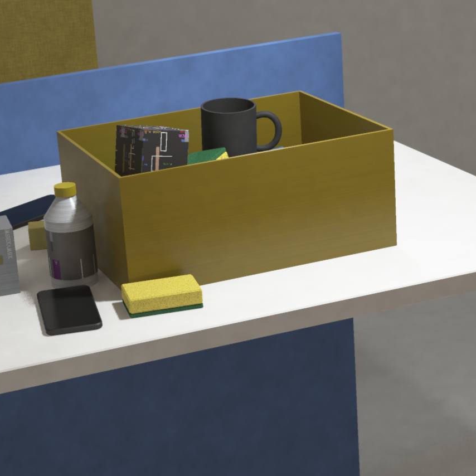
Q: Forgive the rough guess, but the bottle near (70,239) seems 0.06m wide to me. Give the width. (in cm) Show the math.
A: Distance from the camera ≈ 194.0 cm
Endpoints: (45, 237), (93, 232)
Span in the image = √((93 - 45)² + (237 - 232)²) = 48 px
Focal length ≈ 1420 px
True span = distance from the camera · span in the image / focal length = 194.0 · 48 / 1420 = 6.6 cm
